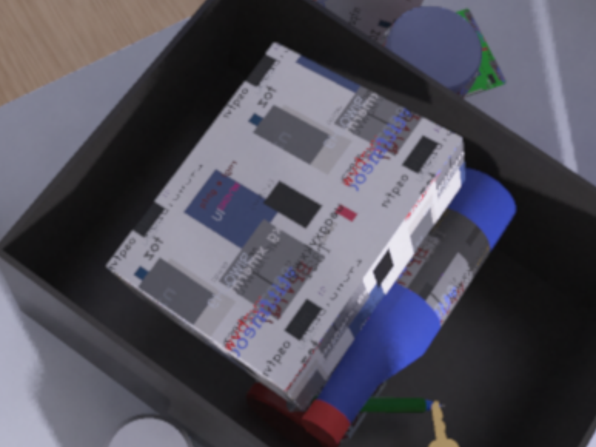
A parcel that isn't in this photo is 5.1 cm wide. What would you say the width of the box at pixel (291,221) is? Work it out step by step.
Depth ~ 69.0 cm
Opposite edges: (197, 145), (392, 281)
Size in the image = sqrt((392 - 197)**2 + (281 - 145)**2) = 238 px
Focal length ~ 970 px
Physical size = depth * size in the image / focal length = 69.0 * 238 / 970 = 16.9 cm
